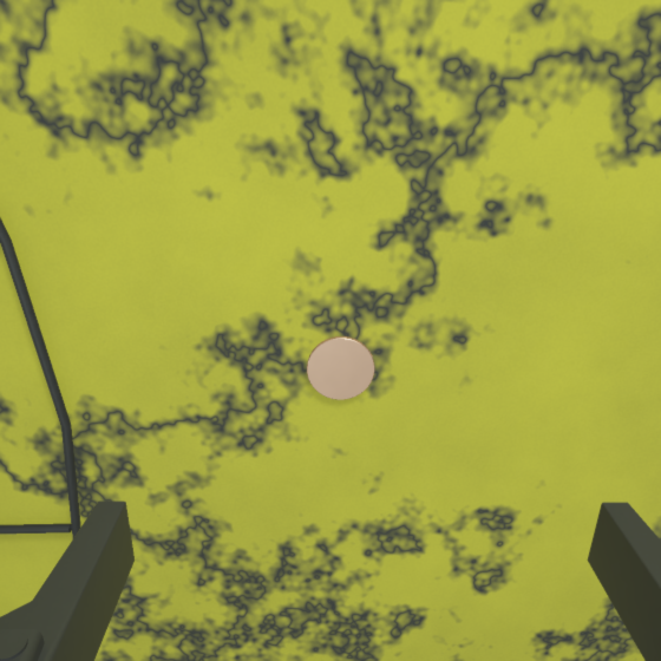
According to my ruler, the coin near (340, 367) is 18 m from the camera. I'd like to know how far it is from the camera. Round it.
It looks closer to 18 centimeters, so I'd double-check that 18 m.
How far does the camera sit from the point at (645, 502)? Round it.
20 centimeters
